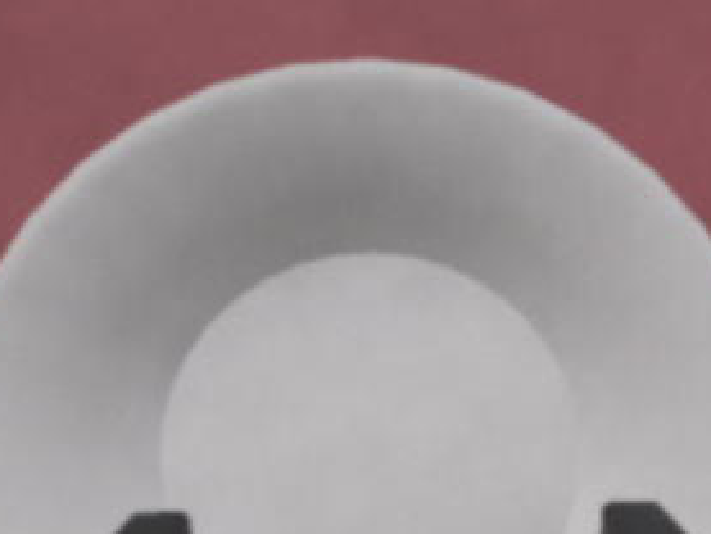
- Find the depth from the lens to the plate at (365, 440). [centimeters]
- 15.3 centimetres
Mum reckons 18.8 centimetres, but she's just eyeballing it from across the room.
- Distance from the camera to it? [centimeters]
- 15.3 centimetres
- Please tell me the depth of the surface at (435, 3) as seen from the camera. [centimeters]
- 14.9 centimetres
